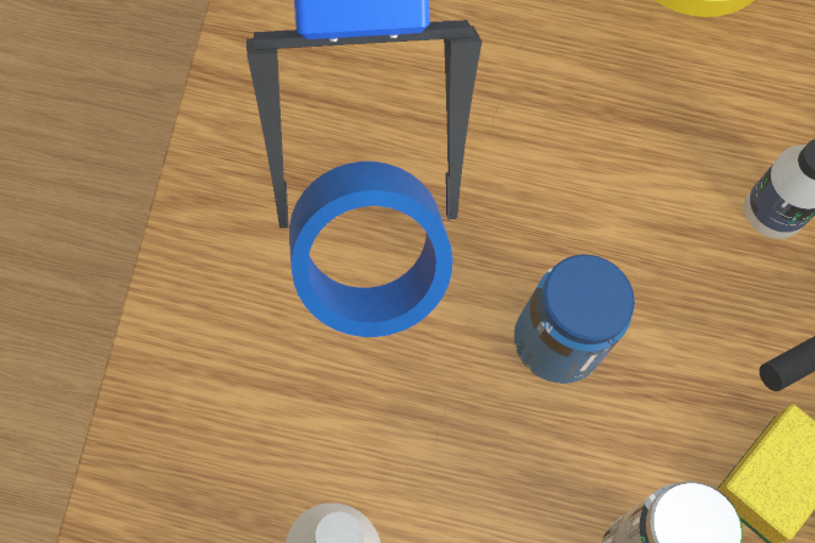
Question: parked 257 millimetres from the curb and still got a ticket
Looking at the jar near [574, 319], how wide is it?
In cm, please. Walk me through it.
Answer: Distance: about 103.7 cm
Edge pixels: (536, 288), (612, 349)
Size in the image = sqrt((612 - 536)^2 + (349 - 288)^2) = 97 px
Focal length: about 1440 px
Physical size = distance * size in the image / focal length = 103.7 * 97 / 1440 = 7.0 cm
